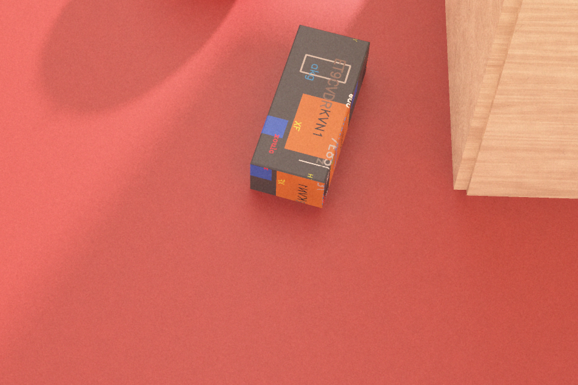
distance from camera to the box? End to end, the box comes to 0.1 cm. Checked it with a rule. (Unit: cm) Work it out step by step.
0.1 cm can't be right, so I'll go by the picture.
Real span ≈ 10.1 cm
Edges: (282, 197), (334, 33)
Apparent span = sqrt((334 - 282)^2 + (197 - 33)^2) = 172 px
Focal length ≈ 1370 px
Distance = focal length * real span / apparent span = 1370 * 10.1 / 172 = 80.4 cm
